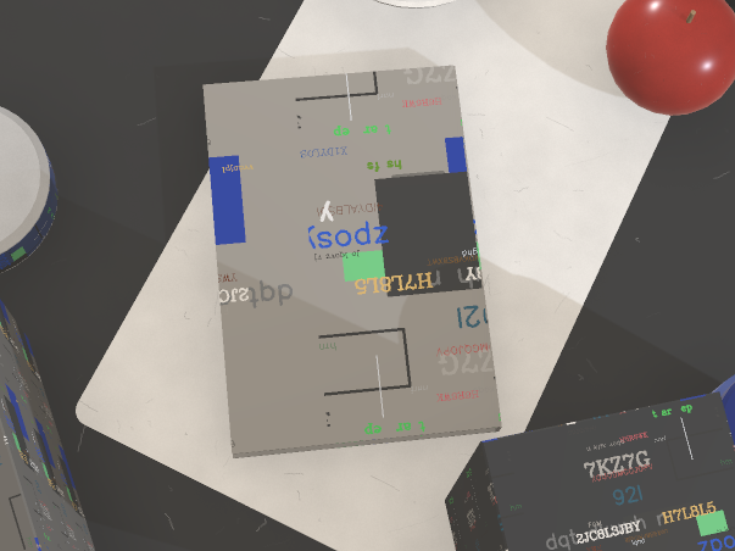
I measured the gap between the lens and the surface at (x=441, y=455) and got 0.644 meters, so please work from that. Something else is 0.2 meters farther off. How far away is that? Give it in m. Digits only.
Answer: 0.844
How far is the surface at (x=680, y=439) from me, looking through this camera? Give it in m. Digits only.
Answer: 0.508
